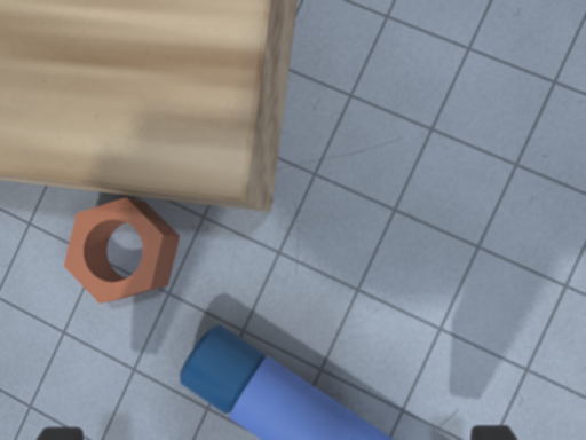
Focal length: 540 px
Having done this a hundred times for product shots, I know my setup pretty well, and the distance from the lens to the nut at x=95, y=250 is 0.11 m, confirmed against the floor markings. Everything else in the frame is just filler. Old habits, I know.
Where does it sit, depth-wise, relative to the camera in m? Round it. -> 0.11
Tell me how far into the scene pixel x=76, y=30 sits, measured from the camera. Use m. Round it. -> 0.09
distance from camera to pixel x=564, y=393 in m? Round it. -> 0.1
